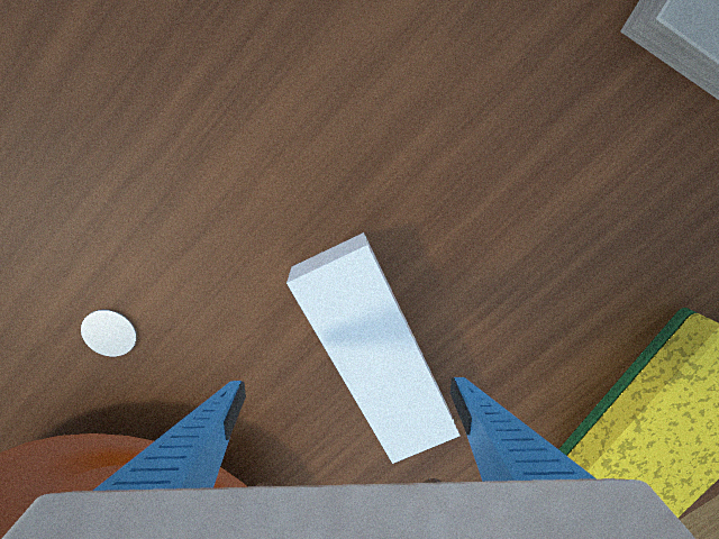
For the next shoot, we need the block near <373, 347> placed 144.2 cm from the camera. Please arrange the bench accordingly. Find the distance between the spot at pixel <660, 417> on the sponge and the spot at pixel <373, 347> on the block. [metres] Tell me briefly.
About 0.156 m.
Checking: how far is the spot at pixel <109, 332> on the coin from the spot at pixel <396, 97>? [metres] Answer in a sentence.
It comes to 0.175 m.
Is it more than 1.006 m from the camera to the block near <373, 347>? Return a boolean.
False
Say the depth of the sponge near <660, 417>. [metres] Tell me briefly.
Depth: 0.199 m.
